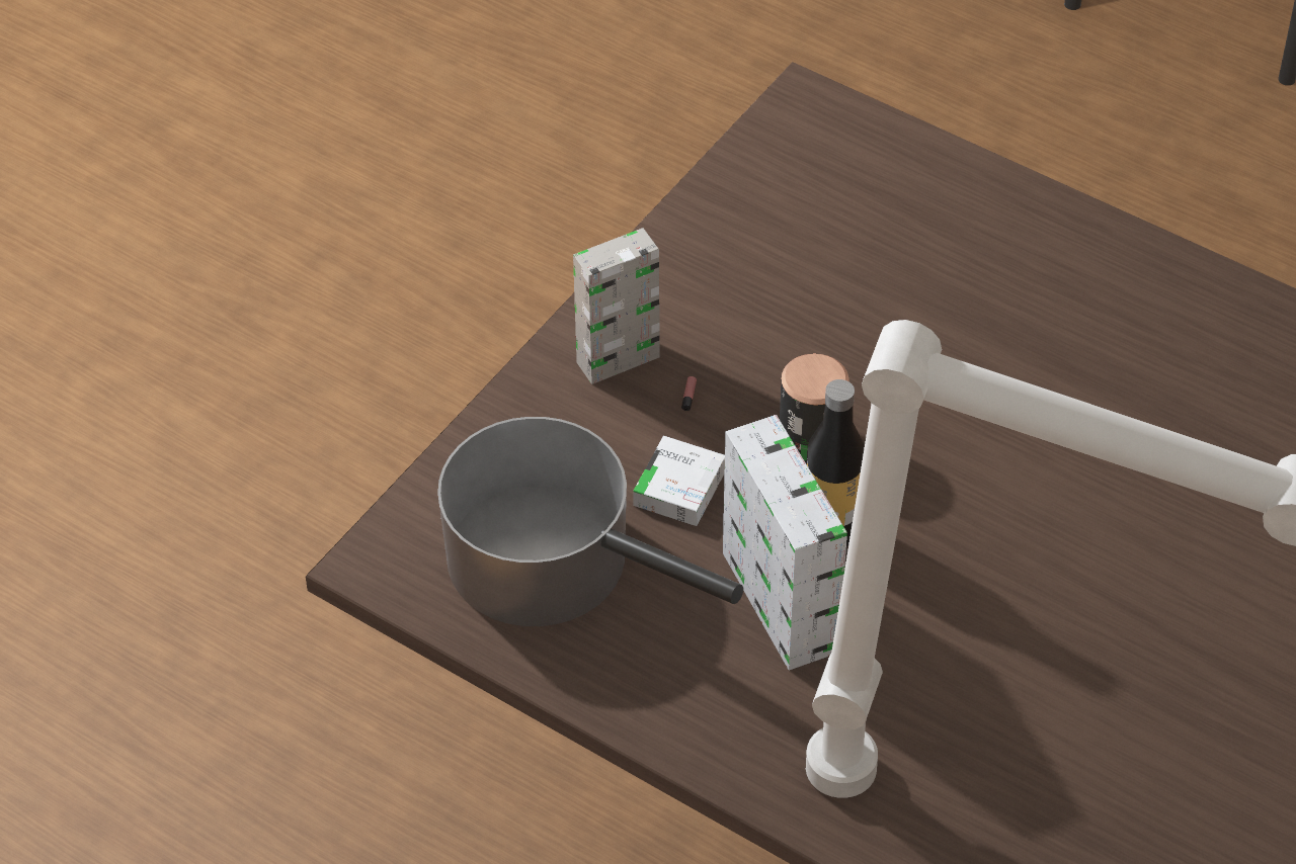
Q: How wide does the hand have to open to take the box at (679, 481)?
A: 0.08 m
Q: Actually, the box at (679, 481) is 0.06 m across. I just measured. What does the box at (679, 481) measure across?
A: 0.06 m
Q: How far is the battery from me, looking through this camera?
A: 2.52 m
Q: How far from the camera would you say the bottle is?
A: 2.34 m
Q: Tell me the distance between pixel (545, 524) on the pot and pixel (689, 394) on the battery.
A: 0.18 m
